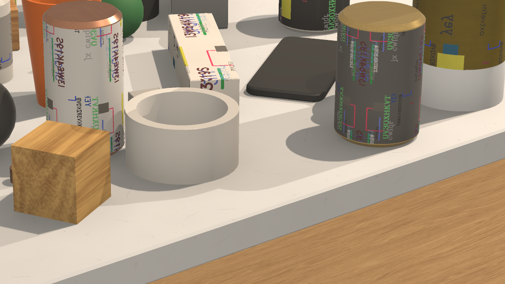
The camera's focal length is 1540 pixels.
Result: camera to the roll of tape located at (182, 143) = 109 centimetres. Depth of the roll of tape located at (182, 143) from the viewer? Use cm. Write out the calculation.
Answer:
Depth ≈ 109.0 cm (given)
There's nothing to calculate: the depth is 109.0 cm.
